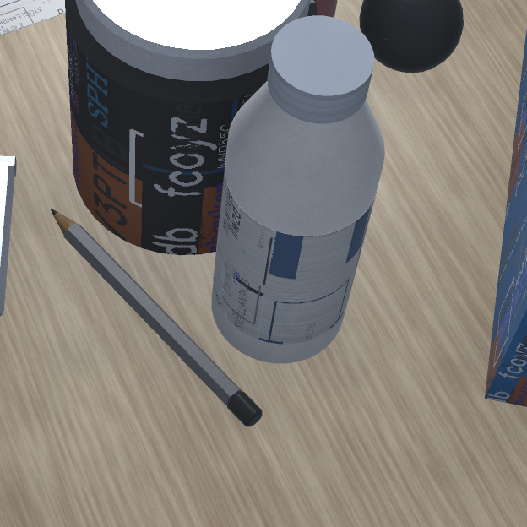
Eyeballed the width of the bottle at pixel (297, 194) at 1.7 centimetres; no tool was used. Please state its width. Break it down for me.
Distance from the camera ≈ 45.0 cm
Opposite edges: (223, 181), (374, 197)
Size in the image = √((374 − 223)² + (197 − 181)²) = 152 px
Focal length ≈ 1420 px
Real size = distance from the camera × size in the image ÷ focal length = 45.0 × 152 ÷ 1420 = 4.8 cm
